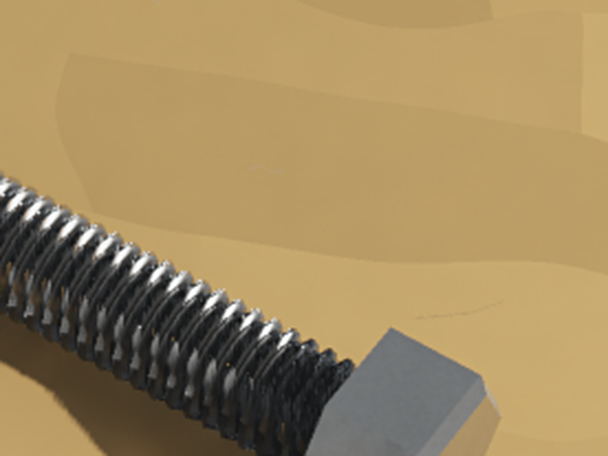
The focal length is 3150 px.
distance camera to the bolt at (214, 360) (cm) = 46.4
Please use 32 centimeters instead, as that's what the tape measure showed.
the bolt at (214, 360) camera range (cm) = 32
